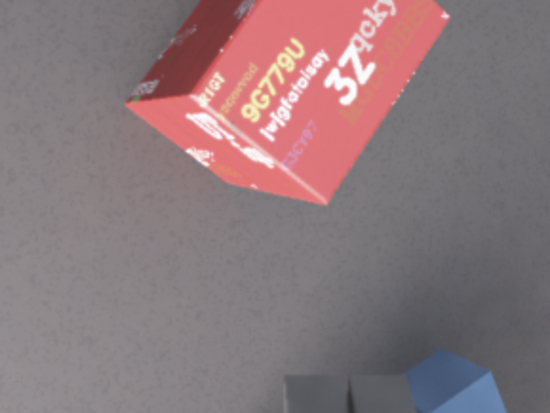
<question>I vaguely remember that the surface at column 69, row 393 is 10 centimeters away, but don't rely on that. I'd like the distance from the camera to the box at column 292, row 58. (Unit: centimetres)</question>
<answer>17.7 centimeters.</answer>
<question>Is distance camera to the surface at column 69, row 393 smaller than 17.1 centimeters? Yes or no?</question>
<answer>No.</answer>
